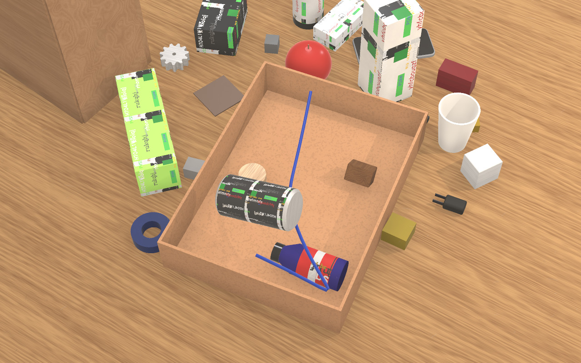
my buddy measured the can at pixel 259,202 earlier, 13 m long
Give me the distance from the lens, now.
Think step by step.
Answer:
13 m can't be right, so I'll go by the picture.
Actual size ≈ 13.3 cm
Endpoints: (216, 191), (301, 212)
Size in pixels = √((301 − 216)² + (212 − 191)²) = 88 px
Focal length ≈ 910 px
Distance = focal length × actual size ÷ size in pixels = 910 × 13.3 ÷ 88 = 137.5 cm
